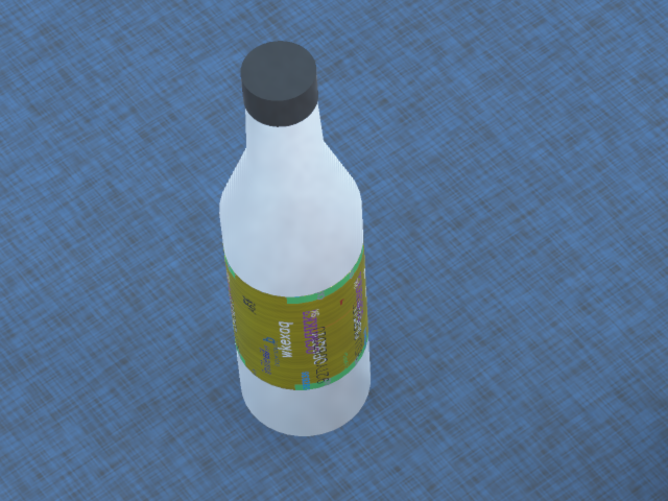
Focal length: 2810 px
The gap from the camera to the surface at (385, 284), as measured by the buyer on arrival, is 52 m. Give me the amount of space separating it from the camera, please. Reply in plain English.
Roughly 52.1 in. The 52 m figure must have the wrong number or unit.
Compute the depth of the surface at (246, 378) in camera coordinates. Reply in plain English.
It's roughly 49.7 in from the lens.
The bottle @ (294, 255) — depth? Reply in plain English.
About 45.7 in from the camera.
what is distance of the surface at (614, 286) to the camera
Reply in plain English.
Around 51.9 in.
